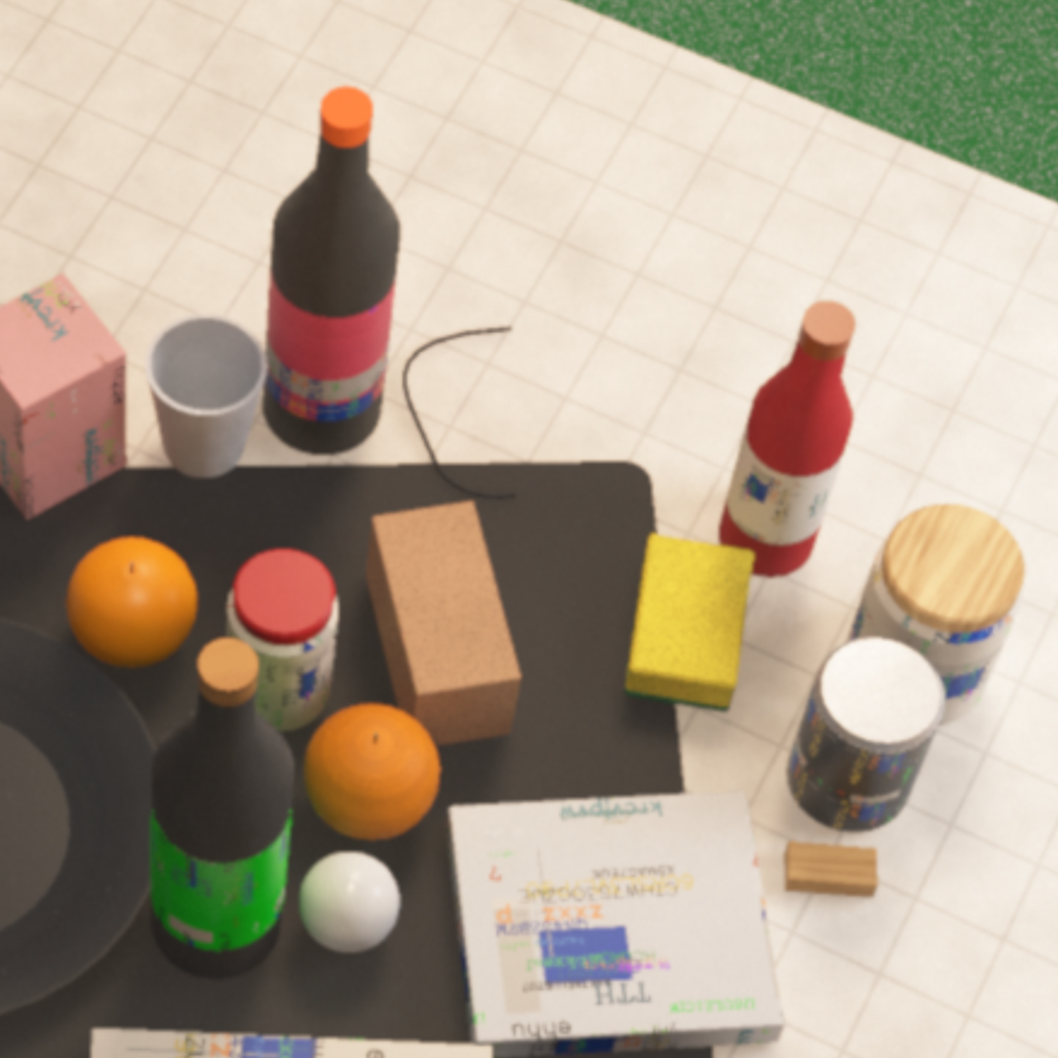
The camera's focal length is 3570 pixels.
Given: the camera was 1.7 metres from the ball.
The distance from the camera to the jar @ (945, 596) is 1.7 metres.
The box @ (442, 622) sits 1.8 metres from the camera.
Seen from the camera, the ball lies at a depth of 1.7 metres.
